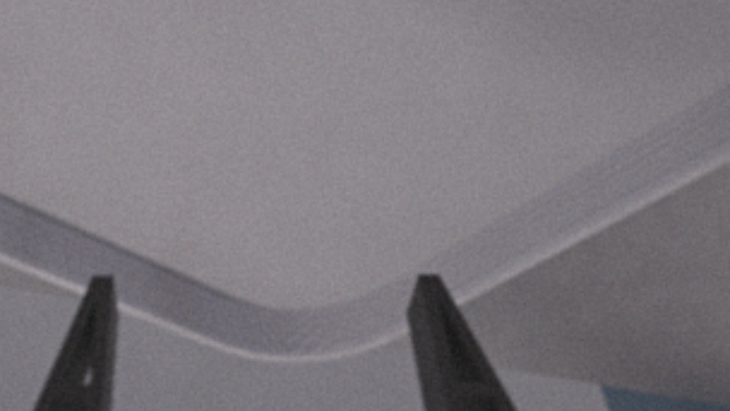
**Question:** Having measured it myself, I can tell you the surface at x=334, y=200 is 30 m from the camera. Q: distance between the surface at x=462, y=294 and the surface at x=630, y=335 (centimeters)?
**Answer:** 12.4 centimeters.

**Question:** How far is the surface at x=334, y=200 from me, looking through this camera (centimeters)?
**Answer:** It looks closer to 30.3 centimeters, so I'd double-check that 30 m.

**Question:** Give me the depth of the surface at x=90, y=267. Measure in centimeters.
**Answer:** 29.4 centimeters.

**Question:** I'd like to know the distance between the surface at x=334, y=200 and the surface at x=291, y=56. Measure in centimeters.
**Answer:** 7.1 centimeters.

